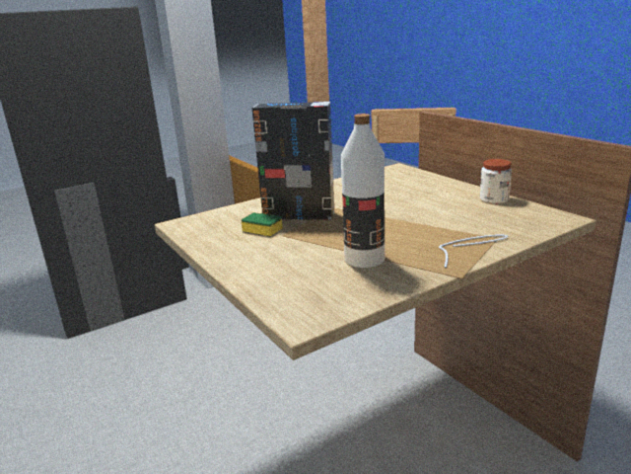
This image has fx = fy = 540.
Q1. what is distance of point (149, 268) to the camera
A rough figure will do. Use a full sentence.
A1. The range from the camera to point (149, 268) is 2.59 meters.

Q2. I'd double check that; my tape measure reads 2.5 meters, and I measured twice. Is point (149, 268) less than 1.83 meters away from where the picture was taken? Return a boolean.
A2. false

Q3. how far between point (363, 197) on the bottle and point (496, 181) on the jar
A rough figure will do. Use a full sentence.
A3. The direct distance between point (363, 197) on the bottle and point (496, 181) on the jar works out to 0.5 meters.

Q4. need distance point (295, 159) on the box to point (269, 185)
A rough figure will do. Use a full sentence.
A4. From point (295, 159) on the box to point (269, 185) it is 0.1 meters.

